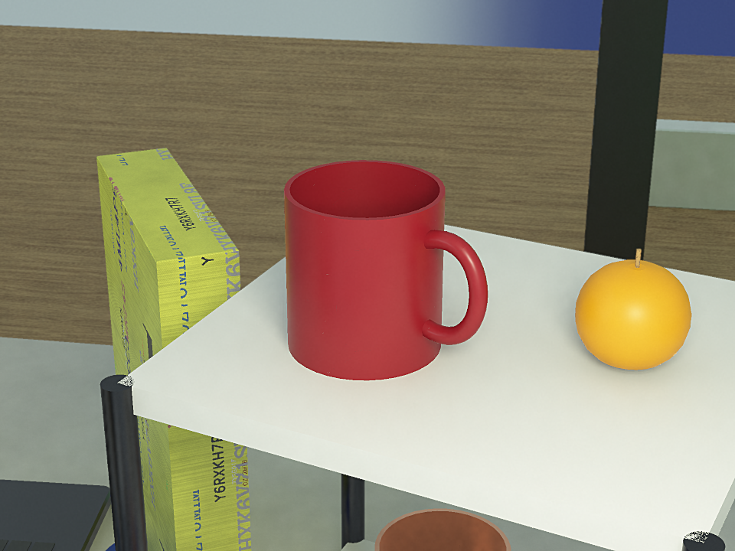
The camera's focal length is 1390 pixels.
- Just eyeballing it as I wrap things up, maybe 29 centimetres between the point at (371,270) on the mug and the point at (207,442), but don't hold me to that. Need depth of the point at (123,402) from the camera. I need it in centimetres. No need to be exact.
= 74
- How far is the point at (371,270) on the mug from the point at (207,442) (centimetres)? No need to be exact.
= 26
